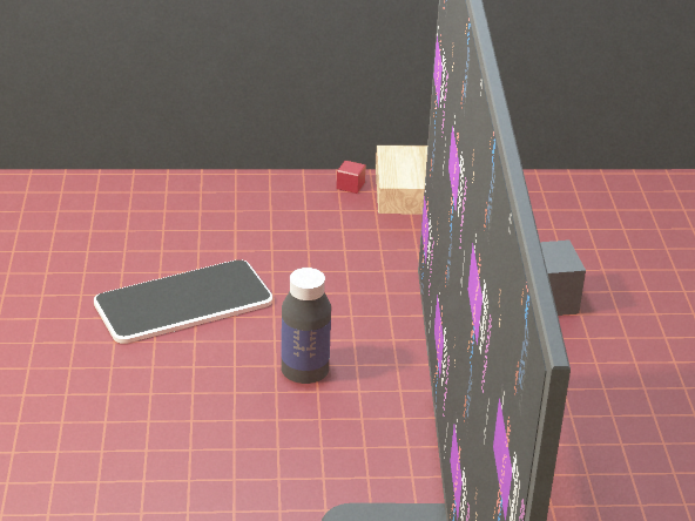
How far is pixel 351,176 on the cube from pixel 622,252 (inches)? The distance from pixel 351,176 on the cube to pixel 622,252 is 11.6 inches.
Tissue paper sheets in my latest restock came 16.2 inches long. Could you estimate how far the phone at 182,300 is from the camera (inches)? Relative to the camera, the phone at 182,300 sits at a depth of 54.3 inches.
